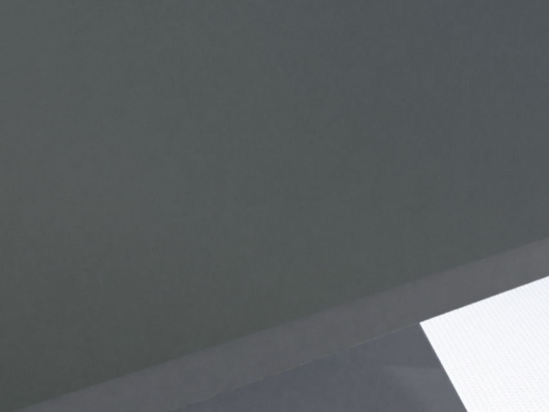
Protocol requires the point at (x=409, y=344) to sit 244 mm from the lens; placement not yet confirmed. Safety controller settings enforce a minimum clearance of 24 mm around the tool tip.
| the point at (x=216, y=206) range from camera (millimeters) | 219 |
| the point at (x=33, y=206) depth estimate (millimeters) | 193 |
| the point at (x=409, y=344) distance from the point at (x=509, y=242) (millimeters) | 153 |
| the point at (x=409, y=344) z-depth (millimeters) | 430 |
